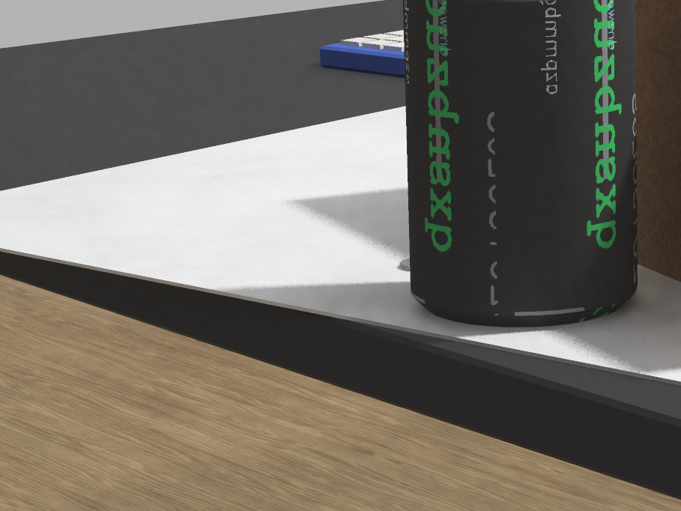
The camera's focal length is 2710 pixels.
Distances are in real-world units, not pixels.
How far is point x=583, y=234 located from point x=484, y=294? 4.4cm
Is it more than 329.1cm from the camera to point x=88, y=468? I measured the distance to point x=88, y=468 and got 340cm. yes
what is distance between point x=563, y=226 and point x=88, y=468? 236.5cm
